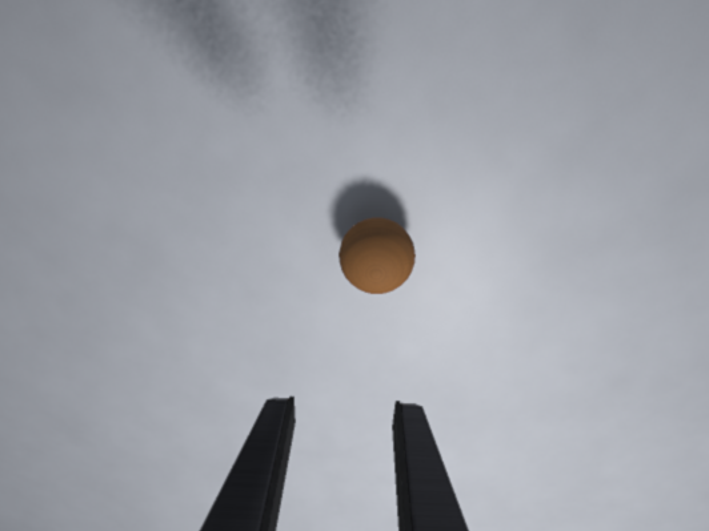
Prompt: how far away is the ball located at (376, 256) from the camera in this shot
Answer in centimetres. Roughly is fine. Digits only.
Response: 19

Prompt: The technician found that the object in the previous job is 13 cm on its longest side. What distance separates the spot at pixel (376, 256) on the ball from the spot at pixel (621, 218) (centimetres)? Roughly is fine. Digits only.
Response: 13

